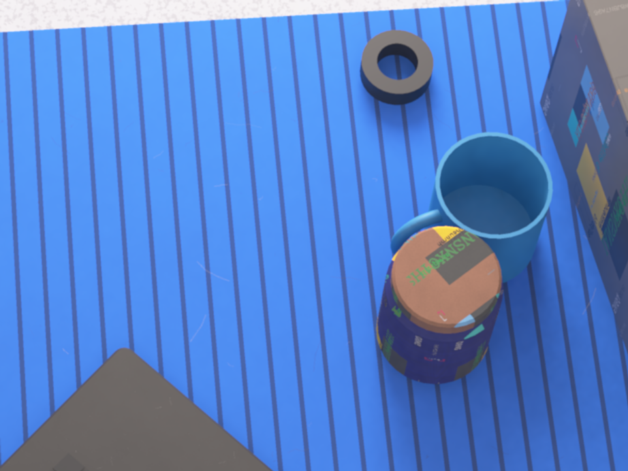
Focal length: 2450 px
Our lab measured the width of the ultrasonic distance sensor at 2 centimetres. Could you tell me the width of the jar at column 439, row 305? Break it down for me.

Depth ≈ 173.2 cm
Edge pixels: (383, 289), (495, 321)
Apparent size = √((495 - 383)² + (321 - 289)²) = 116 px
True size = depth × apparent size / focal length = 173.2 × 116 / 2450 = 8.2 cm
